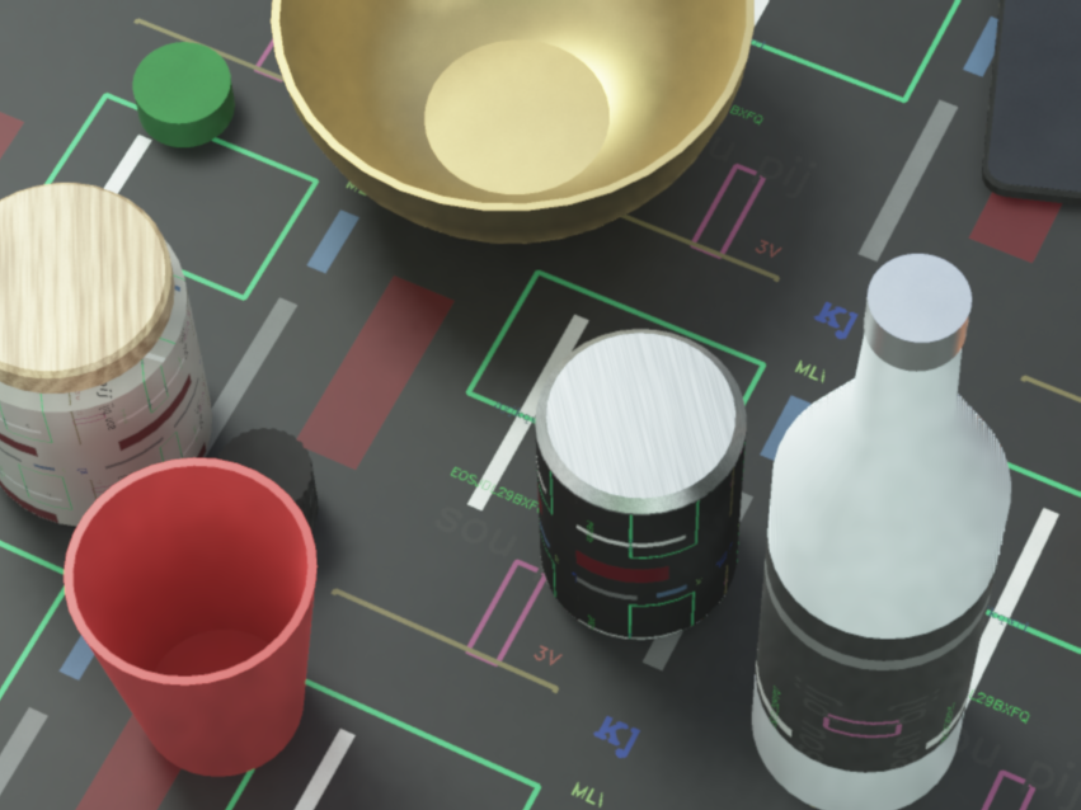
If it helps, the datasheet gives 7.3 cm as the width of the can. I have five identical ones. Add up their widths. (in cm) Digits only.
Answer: 36.5
